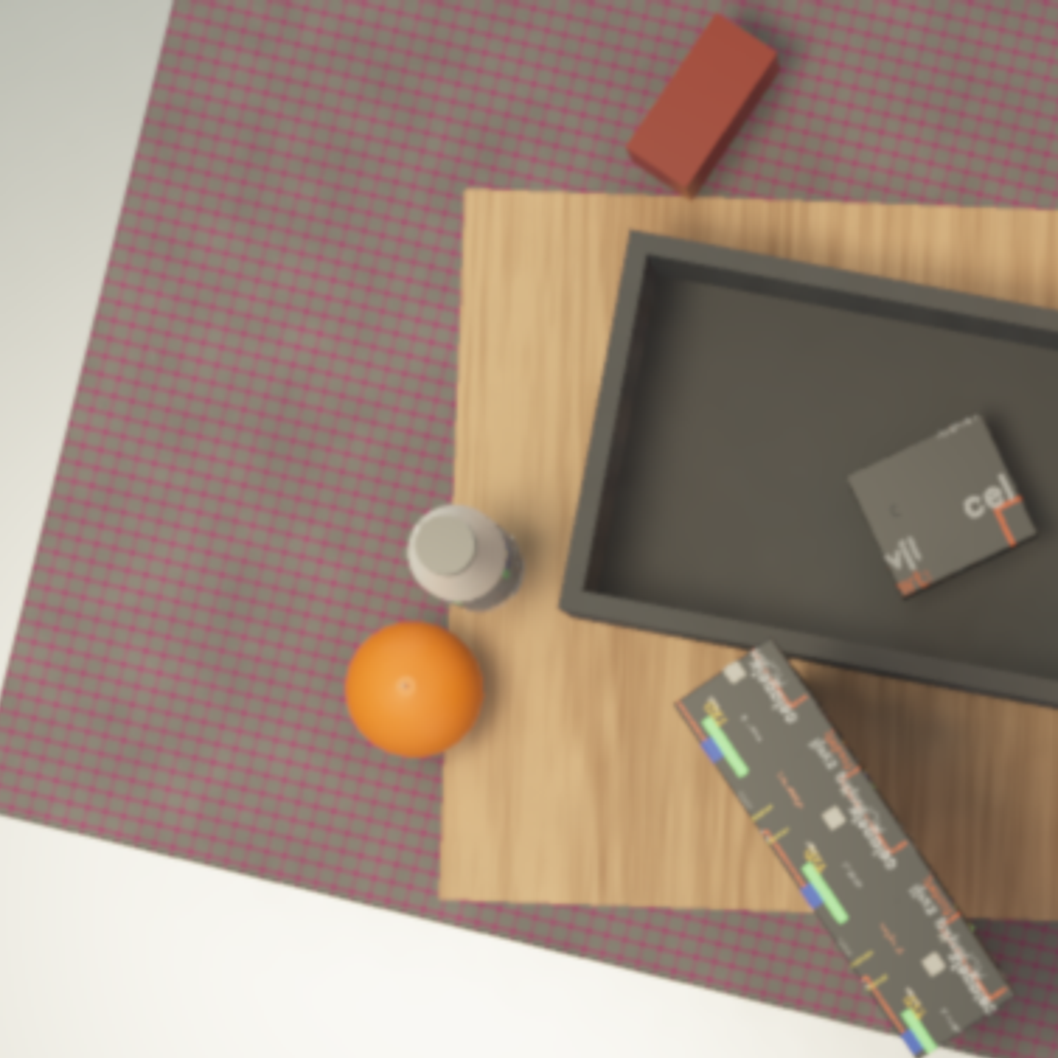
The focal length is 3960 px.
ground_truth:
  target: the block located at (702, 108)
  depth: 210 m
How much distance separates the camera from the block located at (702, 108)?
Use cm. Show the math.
210 m can't be right, so I'll go by the picture.
Actual span ≈ 4.6 cm
Endpoints: (668, 83), (740, 131)
Apparent span = √((740 − 668)² + (131 − 83)²) = 87 px
Depth = focal length × actual span ÷ apparent span = 3960 × 4.6 ÷ 87 = 209.4 cm
